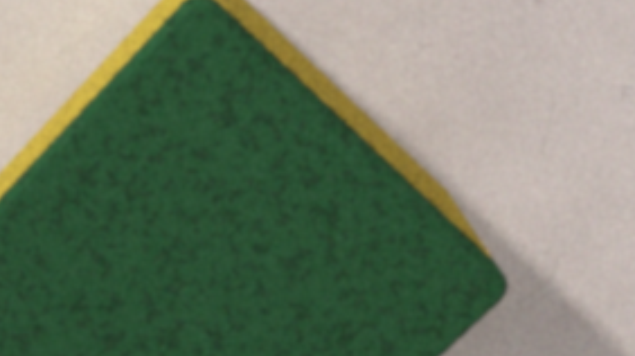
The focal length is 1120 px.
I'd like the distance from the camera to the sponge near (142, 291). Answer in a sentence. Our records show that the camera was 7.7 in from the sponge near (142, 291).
That's given as 7.7 in.

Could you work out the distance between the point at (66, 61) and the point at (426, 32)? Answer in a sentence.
I get 3 in.

